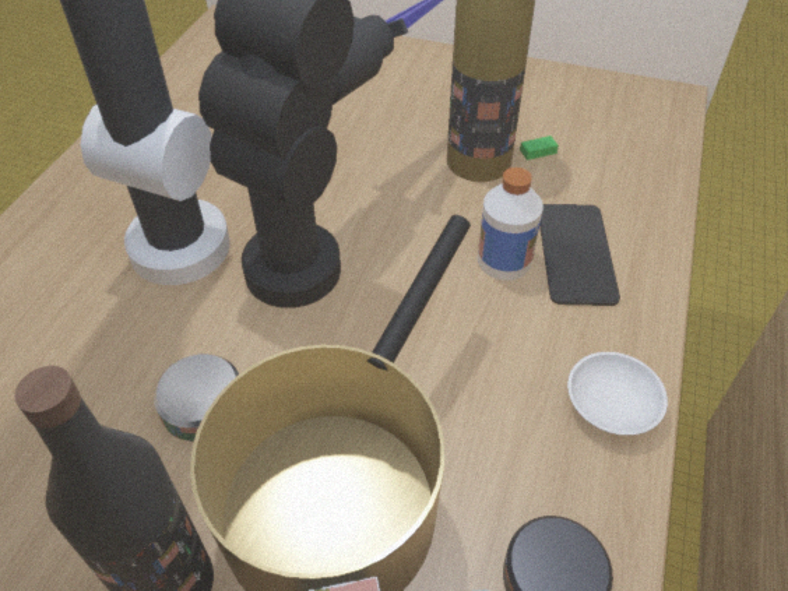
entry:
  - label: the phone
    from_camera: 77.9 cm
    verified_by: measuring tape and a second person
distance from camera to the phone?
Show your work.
Depth = 77.9 cm (from the question)
No estimate is needed, so the answer is 77.9 cm.
